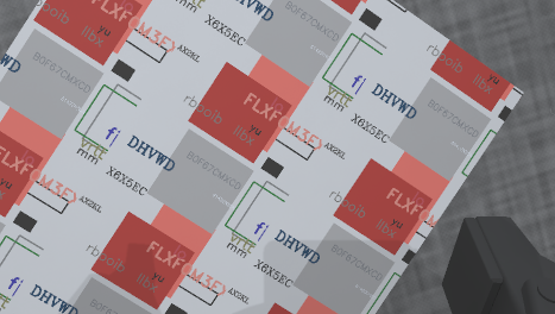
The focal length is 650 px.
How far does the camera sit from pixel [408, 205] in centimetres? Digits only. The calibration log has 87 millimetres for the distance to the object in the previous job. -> 31.9
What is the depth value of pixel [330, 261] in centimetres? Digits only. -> 31.6
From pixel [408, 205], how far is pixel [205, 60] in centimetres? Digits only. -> 11.8
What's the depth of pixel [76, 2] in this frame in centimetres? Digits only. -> 27.7
